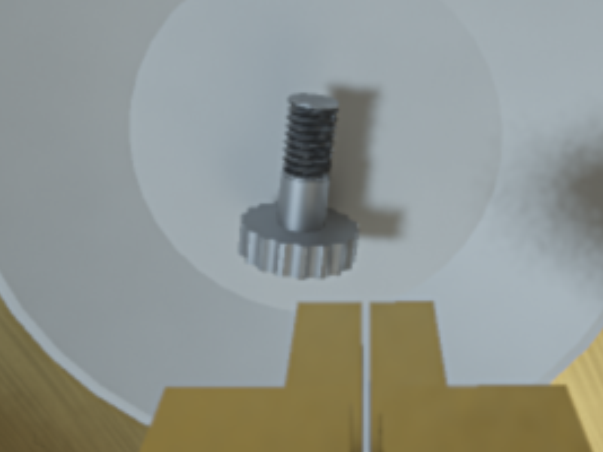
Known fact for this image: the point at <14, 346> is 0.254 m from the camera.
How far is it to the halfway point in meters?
0.127 m
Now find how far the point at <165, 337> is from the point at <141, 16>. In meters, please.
About 0.091 m
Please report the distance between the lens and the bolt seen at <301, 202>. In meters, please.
About 0.2 m
